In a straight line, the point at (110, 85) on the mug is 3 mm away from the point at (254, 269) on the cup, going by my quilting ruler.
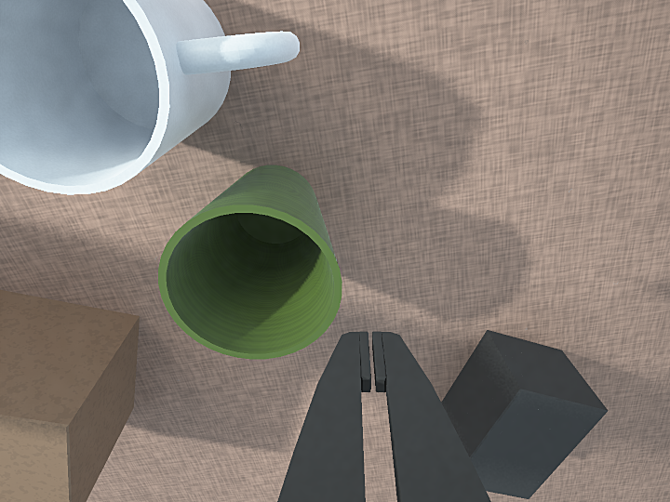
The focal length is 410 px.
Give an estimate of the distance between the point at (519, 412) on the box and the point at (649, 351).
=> 131 mm.
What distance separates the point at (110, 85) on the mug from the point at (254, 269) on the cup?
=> It looks closer to 114 mm, so I'd double-check that 3 mm.
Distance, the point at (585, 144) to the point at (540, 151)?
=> 25 mm.
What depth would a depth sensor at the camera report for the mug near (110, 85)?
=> 201 mm.
